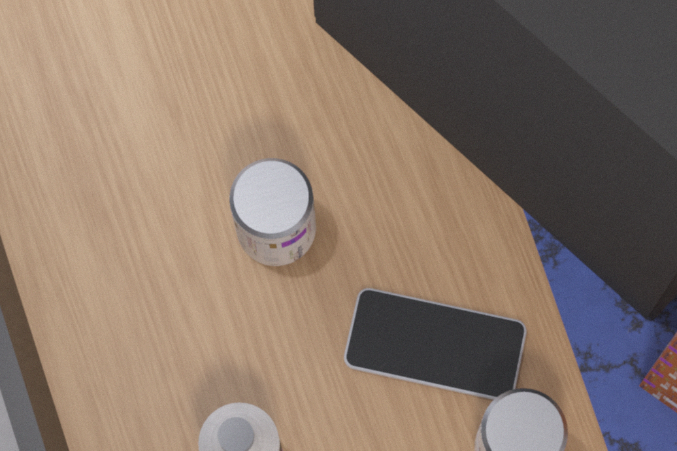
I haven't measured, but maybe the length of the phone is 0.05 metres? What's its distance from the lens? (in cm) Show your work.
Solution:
Actual size ≈ 15.8 cm
Edges: (350, 326), (519, 362)
Size in the image = √((519 − 350)² + (362 − 326)²) = 173 px
Focal length ≈ 1980 px
Depth = focal length × actual size / size in the image = 1980 × 15.8 / 173 = 180.8 cm
